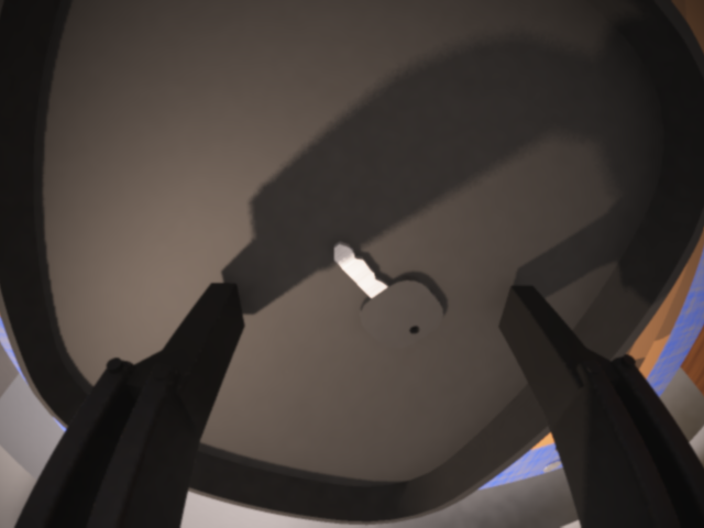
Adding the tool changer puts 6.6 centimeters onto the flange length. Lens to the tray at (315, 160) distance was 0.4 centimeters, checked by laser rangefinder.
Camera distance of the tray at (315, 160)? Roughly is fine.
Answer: That 0.4 centimeters doesn't fit this picture. I'd estimate 9 centimeters.
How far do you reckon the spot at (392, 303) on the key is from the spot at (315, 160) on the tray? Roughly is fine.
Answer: about 5 centimeters
